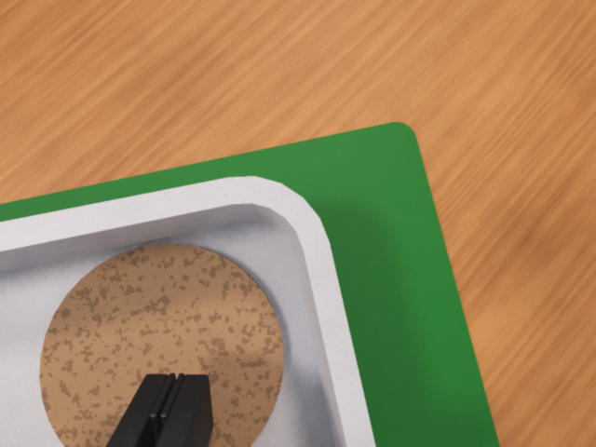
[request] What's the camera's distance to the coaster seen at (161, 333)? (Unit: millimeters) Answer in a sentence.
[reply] The depth is 129 millimetres.
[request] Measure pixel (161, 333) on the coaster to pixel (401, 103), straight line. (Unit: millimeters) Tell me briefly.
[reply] About 135 millimetres, straight-line.
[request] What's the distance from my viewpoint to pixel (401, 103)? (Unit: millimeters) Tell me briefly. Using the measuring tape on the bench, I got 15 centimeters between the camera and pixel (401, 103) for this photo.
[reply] Based on your figure, 150 millimetres.
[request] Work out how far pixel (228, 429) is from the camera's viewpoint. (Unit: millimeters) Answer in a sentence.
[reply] That's 124 millimetres.
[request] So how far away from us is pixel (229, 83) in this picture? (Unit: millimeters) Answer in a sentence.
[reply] It's 145 millimetres away.
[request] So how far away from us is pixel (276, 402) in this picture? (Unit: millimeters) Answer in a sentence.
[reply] It's 130 millimetres away.
